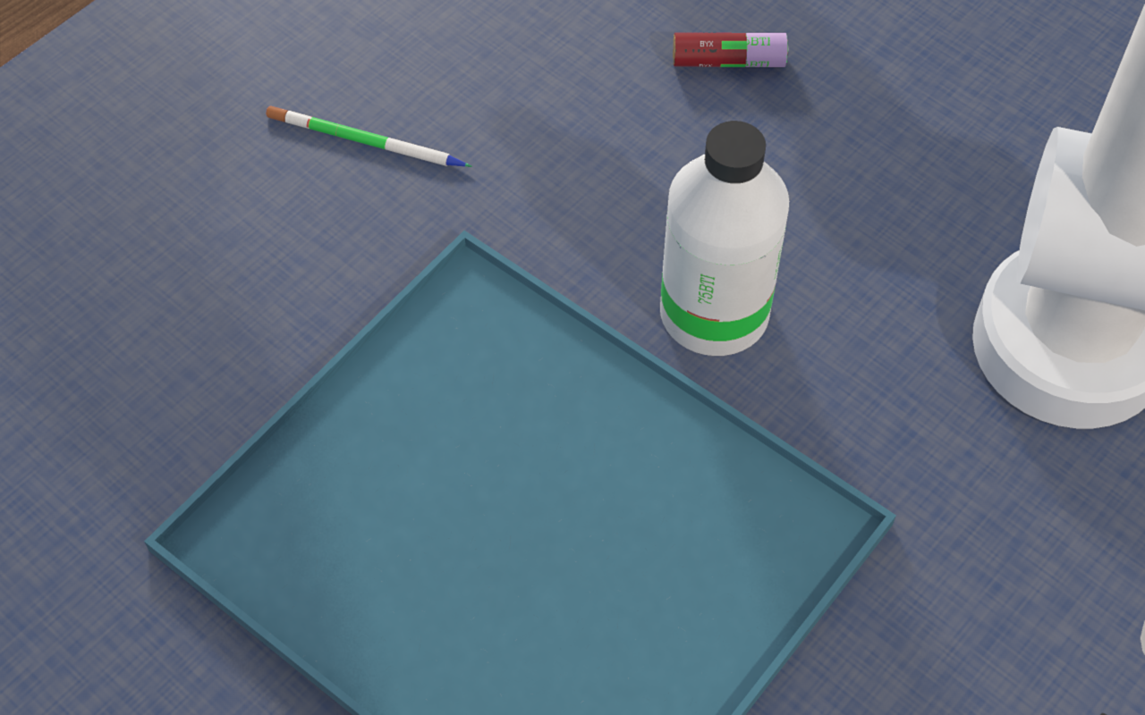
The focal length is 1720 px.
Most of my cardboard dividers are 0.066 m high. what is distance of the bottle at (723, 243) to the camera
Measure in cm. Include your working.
Actual size: about 6.1 cm
Endpoints: (666, 228), (781, 247)
Size in the image = sqrt((781 - 666)^2 + (247 - 228)^2) = 117 px
Distance = focal length * actual size / size in the image = 1720 * 6.1 / 117 = 89.7 cm
